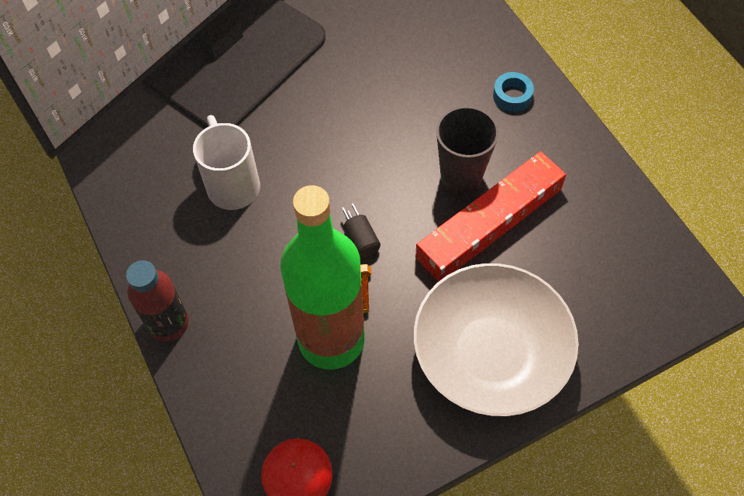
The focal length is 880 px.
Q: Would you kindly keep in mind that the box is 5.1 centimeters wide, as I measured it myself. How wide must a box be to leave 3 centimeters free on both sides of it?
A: 11.1 centimeters
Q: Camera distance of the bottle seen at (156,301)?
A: around 90.9 centimeters
